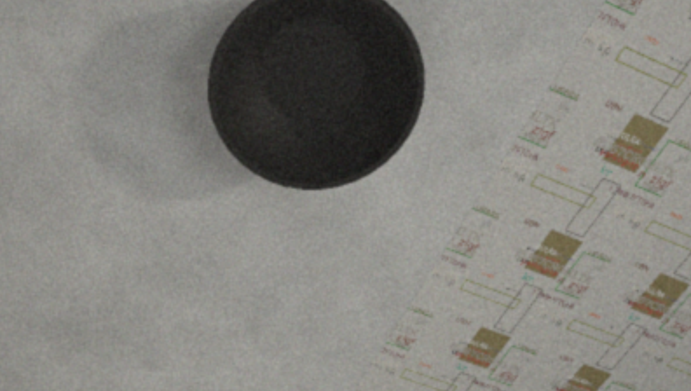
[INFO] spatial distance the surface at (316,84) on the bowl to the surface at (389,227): 8.8 cm
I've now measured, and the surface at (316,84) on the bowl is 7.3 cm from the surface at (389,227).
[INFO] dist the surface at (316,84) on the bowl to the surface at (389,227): 7.3 cm
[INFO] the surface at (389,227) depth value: 30.7 cm
